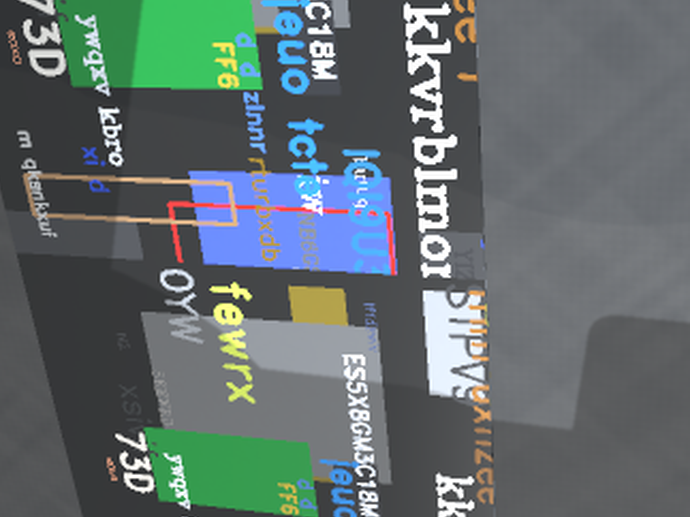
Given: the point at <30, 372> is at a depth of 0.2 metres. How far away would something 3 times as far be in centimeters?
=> 60 cm
